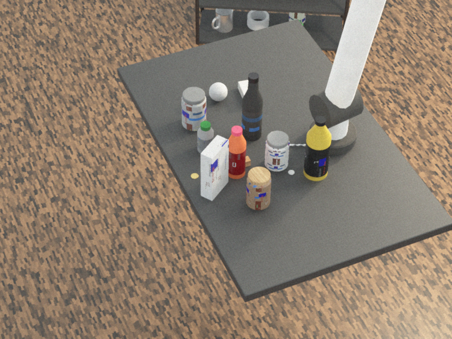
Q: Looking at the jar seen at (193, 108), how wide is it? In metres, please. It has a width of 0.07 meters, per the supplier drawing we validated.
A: The physical width of the jar seen at (193, 108) comes out to 0.07 meters.
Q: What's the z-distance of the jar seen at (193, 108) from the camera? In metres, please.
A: The camera sees the jar seen at (193, 108) at a depth of 3.13 meters.
